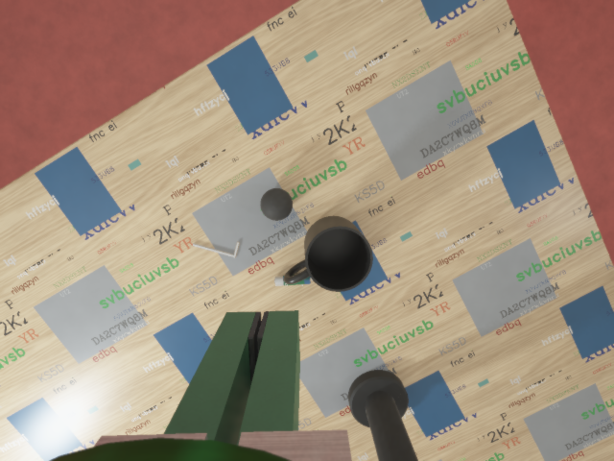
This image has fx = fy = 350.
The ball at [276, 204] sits 43.5cm from the camera.
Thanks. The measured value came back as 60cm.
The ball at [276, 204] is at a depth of 60cm.
